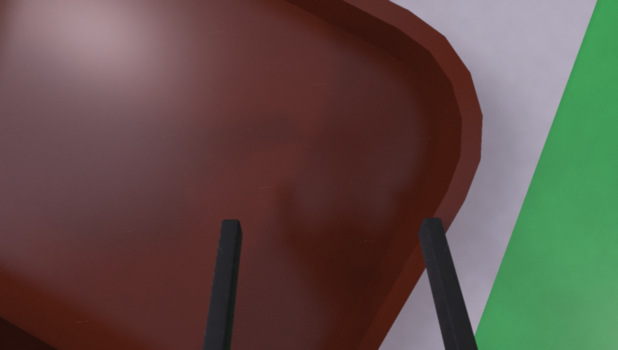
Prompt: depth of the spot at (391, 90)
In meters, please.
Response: 0.169 metres

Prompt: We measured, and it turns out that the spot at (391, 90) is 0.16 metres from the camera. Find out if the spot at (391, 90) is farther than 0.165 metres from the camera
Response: No

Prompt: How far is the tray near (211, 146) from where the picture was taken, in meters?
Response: 0.17 metres

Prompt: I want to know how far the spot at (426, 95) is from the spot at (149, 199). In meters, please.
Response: 0.129 metres

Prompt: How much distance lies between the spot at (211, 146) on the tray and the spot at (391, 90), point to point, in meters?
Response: 0.081 metres

